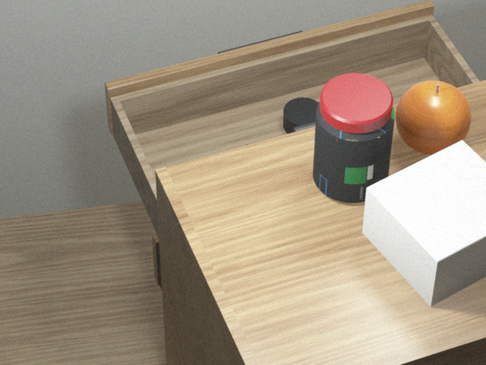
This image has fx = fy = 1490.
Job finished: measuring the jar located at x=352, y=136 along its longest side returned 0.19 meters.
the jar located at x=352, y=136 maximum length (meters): 0.19
